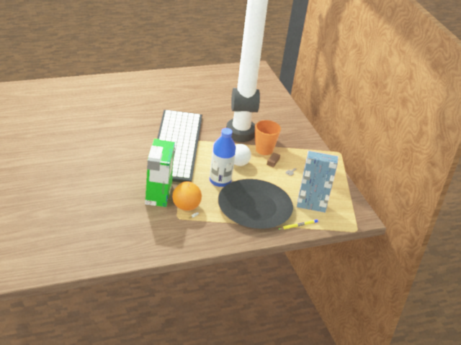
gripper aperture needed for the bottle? That'd be about 0.07 meters.
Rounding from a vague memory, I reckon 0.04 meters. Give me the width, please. 0.07 meters wide.
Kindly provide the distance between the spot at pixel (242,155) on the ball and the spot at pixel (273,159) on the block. Straight line: 0.12 meters.
